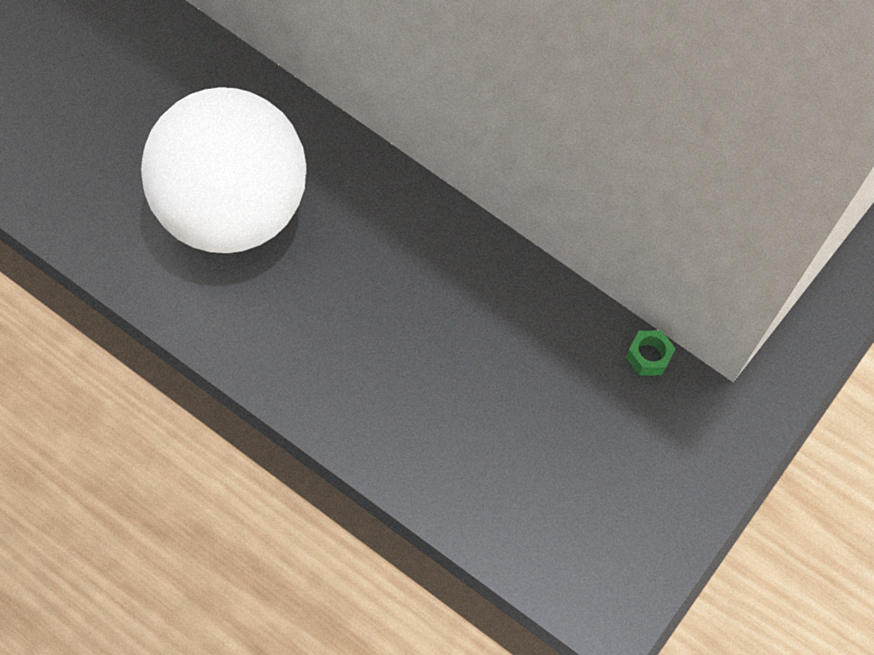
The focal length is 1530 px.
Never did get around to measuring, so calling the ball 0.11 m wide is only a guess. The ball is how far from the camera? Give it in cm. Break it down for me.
Real span ≈ 3.9 cm
Endpoints: (142, 180), (305, 160)
Apparent span = √((305 - 142)² + (180 - 160)²) = 164 px
Distance from the camera = focal length · real span / apparent span = 1530 · 3.9 / 164 = 36.4 cm
